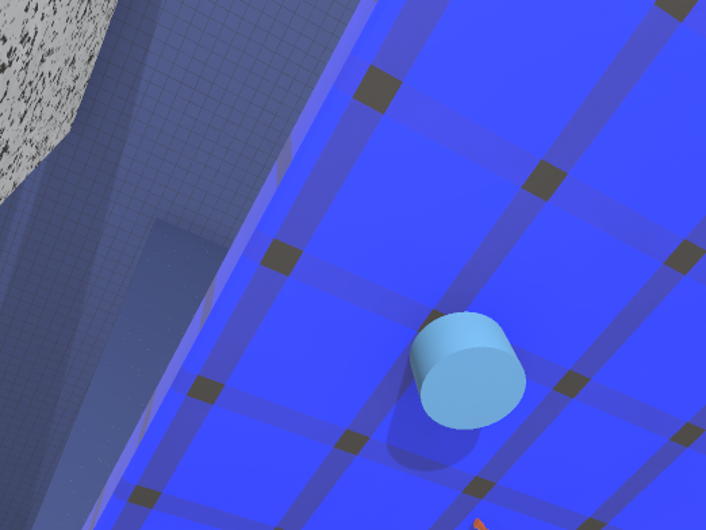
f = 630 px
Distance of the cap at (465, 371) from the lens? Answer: Somewhere near 200 millimetres.
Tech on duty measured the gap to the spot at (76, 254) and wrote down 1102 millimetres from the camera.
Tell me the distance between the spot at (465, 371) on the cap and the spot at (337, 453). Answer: 69 millimetres
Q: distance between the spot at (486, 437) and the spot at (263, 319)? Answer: 100 millimetres
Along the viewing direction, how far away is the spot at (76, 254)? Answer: No need to estimate: it's 1102 millimetres.
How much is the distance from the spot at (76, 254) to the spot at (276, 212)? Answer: 1027 millimetres
